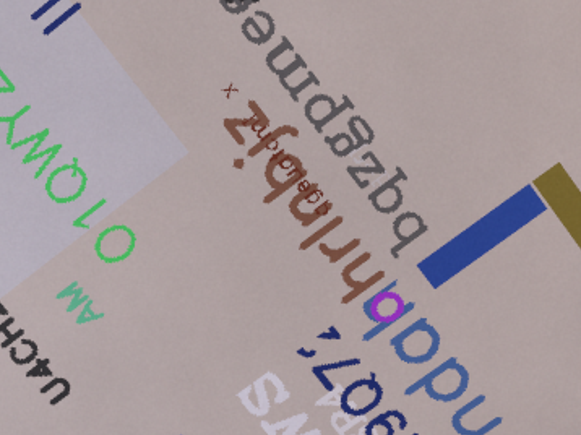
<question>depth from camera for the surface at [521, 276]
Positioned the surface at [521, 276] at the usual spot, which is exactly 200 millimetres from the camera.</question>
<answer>200 millimetres.</answer>
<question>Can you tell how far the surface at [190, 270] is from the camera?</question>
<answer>198 millimetres.</answer>
